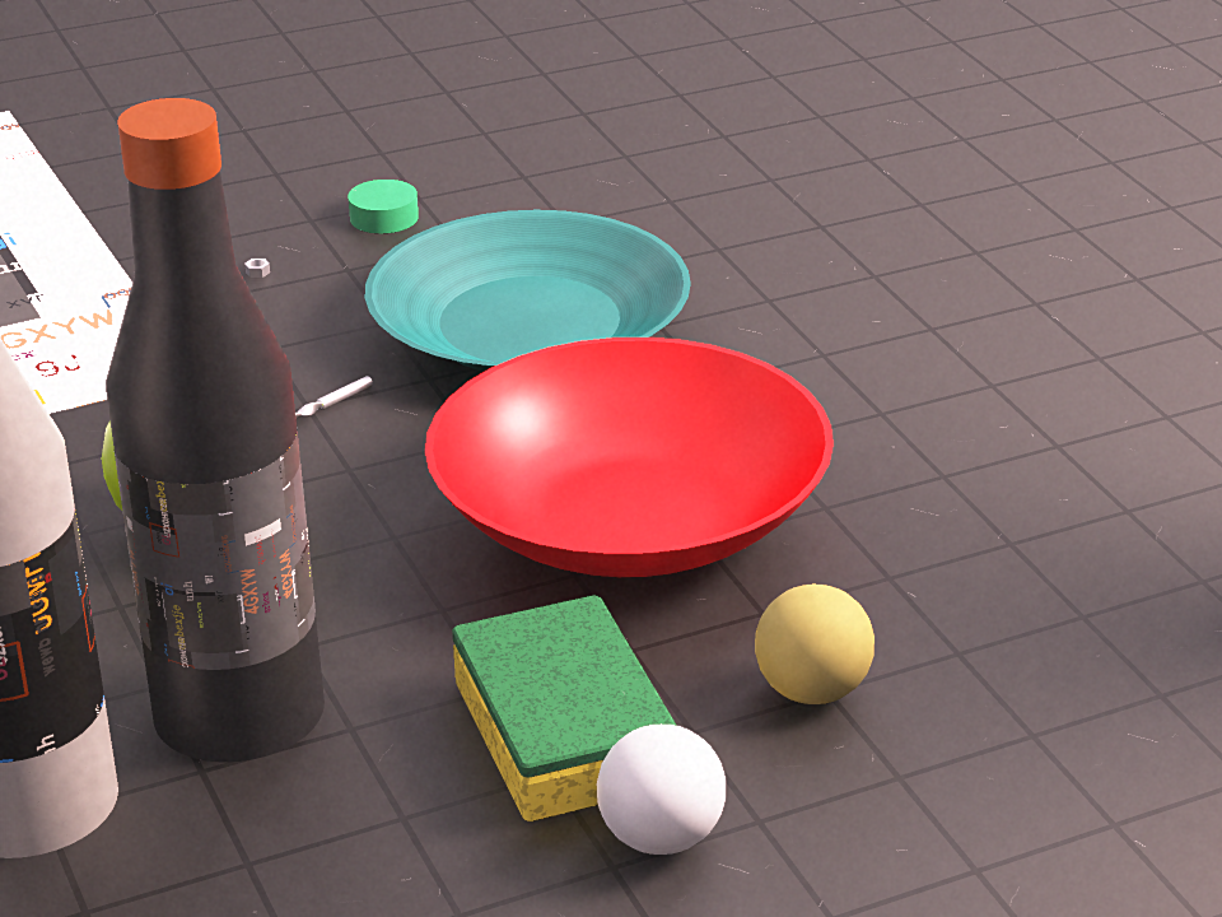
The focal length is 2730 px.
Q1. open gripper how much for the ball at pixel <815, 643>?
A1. 4.2 centimetres

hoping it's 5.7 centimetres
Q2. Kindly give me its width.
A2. 4.2 centimetres

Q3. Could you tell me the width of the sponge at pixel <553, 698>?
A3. 5.9 centimetres

